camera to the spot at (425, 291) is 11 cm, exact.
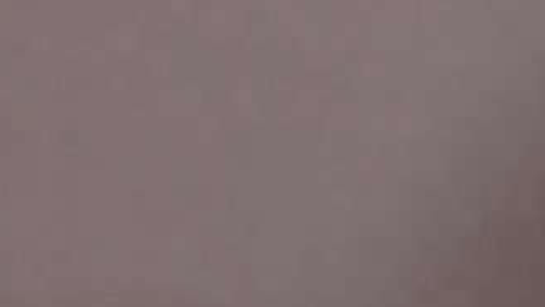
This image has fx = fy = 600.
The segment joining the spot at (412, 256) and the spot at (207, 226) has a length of 4 cm.
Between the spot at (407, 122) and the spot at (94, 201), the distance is 7 cm.
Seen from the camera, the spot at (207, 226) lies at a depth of 12 cm.
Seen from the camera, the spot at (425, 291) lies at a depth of 11 cm.
